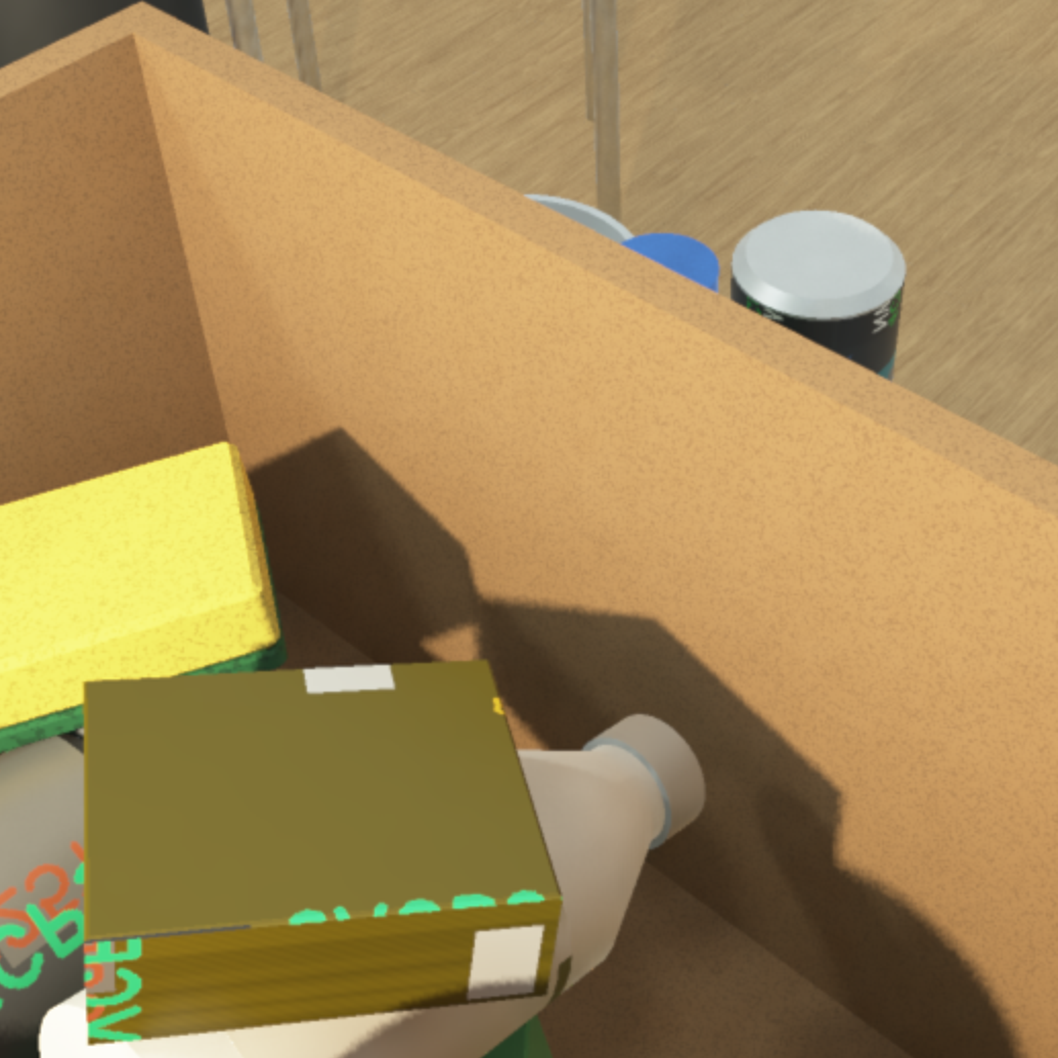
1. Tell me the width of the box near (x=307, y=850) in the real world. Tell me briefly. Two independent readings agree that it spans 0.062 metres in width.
The physical width of the box near (x=307, y=850) comes out to 0.062 metres.
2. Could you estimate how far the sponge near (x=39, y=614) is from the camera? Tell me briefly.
Seen from the camera, the sponge near (x=39, y=614) lies at a depth of 0.301 metres.
